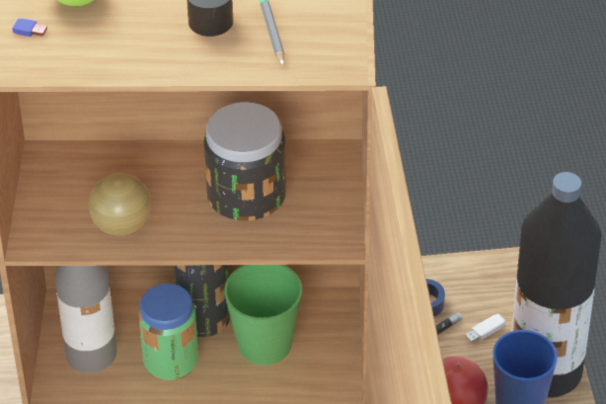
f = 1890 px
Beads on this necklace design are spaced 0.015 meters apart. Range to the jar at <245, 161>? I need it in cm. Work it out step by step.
True span ≈ 12.6 cm
Edge pixels: (242, 102), (246, 219)
Span in pixels = √((246 − 242)² + (219 − 102)²) = 117 px
Distance = focal length × true span ÷ span in pixels = 1890 × 12.6 ÷ 117 = 203.5 cm
